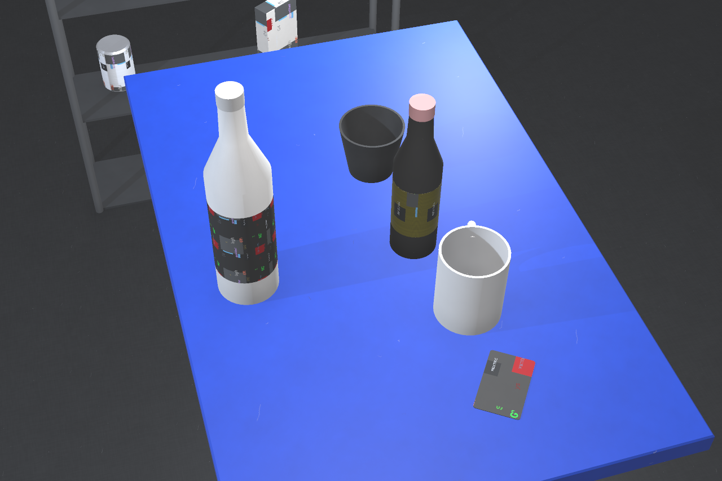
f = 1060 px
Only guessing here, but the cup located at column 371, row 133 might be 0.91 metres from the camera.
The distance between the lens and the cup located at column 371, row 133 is 1.456 metres.
